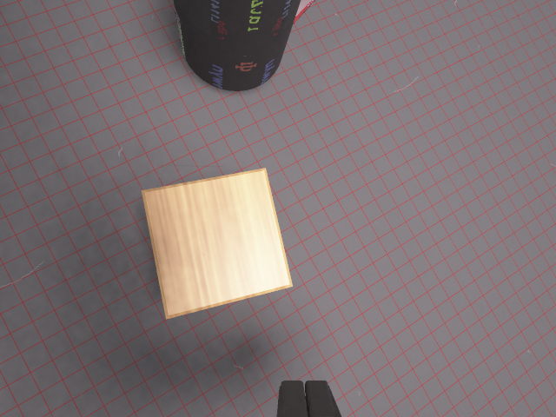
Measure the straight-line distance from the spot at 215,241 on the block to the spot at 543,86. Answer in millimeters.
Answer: About 286 millimeters.
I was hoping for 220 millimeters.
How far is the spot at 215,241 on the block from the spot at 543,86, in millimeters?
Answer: About 286 millimeters.
